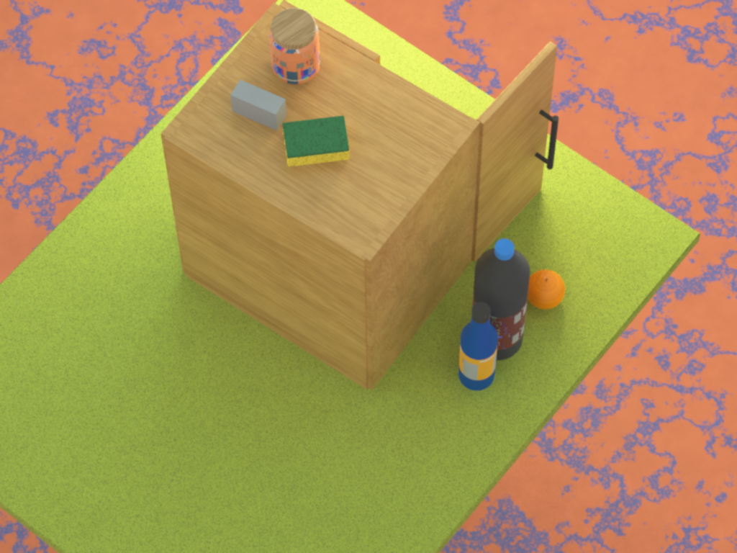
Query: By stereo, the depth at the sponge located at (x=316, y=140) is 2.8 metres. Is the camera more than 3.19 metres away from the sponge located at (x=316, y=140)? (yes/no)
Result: No
